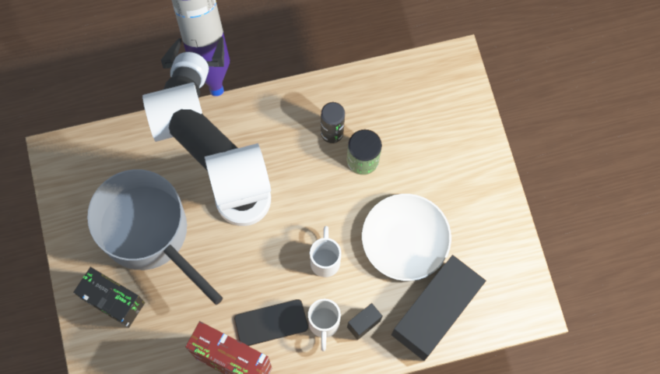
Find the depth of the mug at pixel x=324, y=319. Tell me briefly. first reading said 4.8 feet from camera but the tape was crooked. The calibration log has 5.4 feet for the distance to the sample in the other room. Somewhere near 7.4 feet.
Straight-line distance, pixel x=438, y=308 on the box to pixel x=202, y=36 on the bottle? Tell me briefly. Looks like 2.5 feet.
